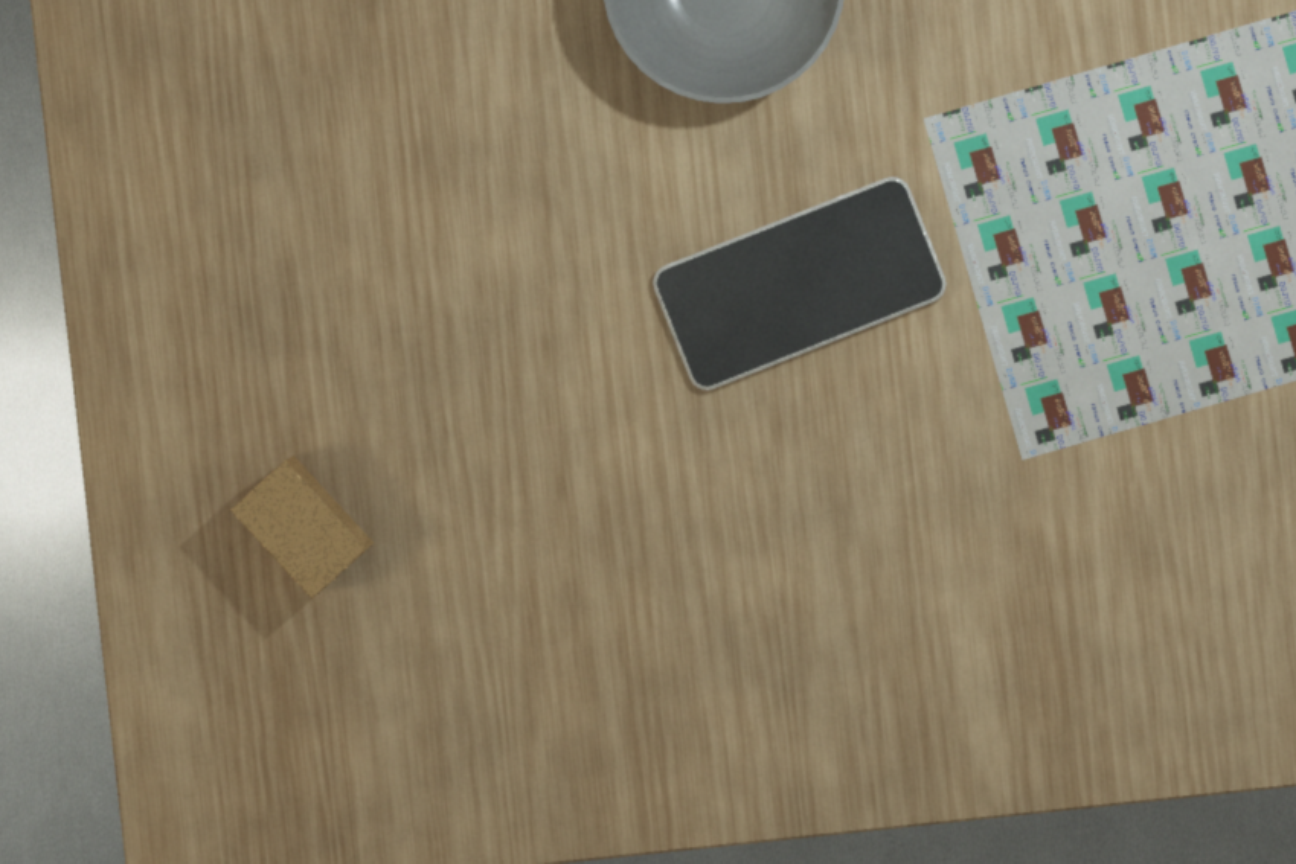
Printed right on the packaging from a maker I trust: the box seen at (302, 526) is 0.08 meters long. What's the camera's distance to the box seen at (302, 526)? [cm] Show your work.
Real size = 8.0 cm (as stated)
Edge pixels: (261, 481), (342, 570)
Size in the image = √((342 - 261)² + (570 - 481)²) = 120 px
Focal length ≈ 3140 px
Distance from the camera = focal length × real size / size in the image = 3140 × 8.0 / 120 = 209.3 cm
